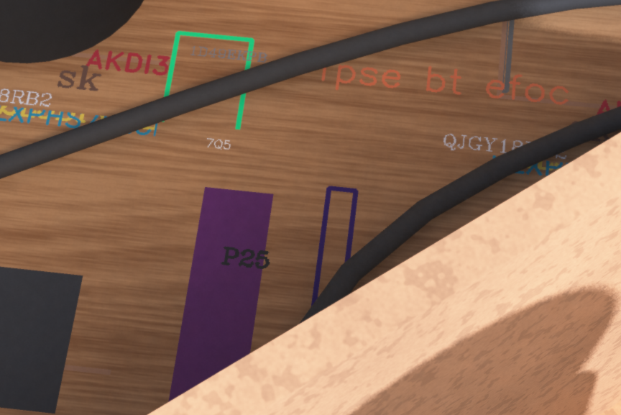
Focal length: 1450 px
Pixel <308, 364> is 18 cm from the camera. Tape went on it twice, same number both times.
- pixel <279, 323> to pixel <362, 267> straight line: 2.3 cm
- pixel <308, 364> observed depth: 18 cm
